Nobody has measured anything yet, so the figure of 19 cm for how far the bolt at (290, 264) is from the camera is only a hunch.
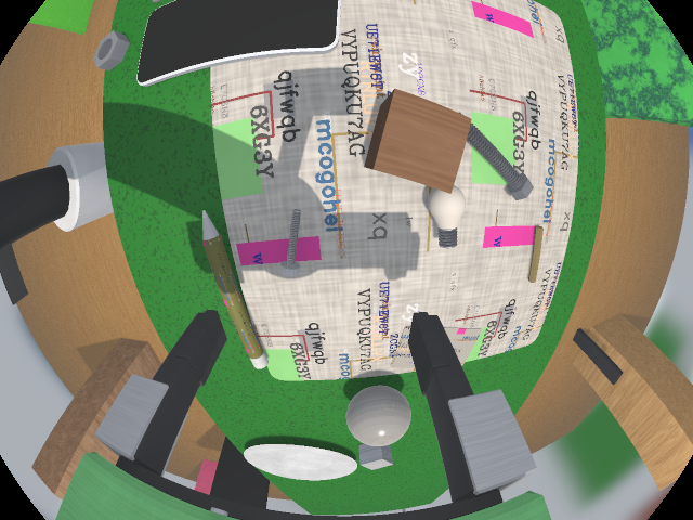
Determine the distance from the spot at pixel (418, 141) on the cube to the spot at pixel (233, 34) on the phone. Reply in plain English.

approx 14.5 cm

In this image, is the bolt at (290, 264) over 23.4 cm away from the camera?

Nope

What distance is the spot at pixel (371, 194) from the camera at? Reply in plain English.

Approximately 16.2 cm.

